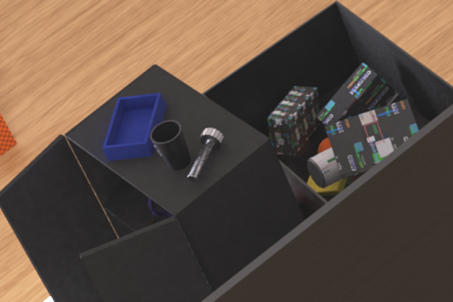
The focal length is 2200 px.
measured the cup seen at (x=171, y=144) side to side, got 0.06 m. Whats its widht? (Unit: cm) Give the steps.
True size ≈ 6.0 cm (your figure)
Answer: 6.0 cm
